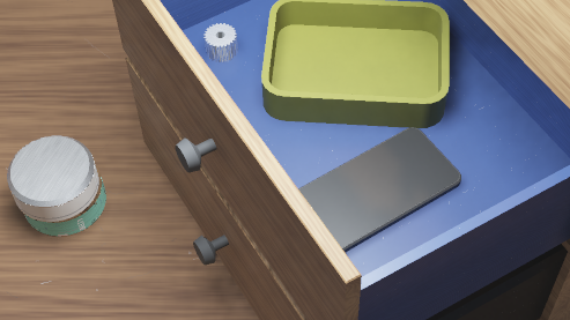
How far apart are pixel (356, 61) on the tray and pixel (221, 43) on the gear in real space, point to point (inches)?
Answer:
4.9
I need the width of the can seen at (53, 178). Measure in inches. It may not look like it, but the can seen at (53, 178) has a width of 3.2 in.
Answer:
3.2
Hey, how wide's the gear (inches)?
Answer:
1.1
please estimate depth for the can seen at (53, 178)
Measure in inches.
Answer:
37.8
